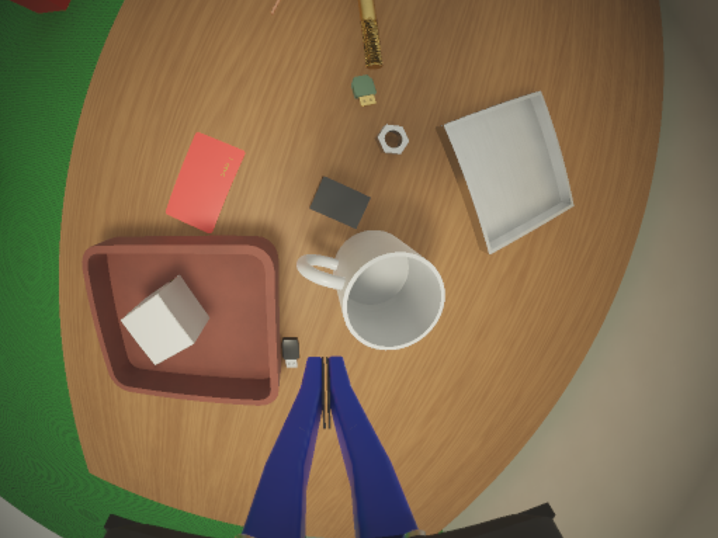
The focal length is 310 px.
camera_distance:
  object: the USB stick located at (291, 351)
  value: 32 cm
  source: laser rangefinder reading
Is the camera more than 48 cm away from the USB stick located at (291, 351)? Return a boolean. False
